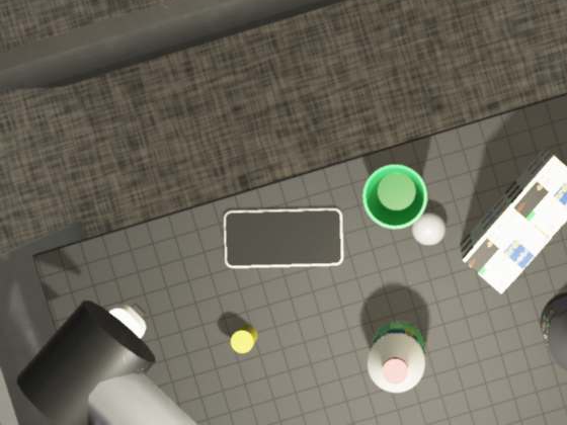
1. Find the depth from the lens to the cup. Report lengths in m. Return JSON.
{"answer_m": 2.56}
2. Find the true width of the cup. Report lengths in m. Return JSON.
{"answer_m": 0.08}
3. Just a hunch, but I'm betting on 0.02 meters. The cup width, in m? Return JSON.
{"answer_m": 0.08}
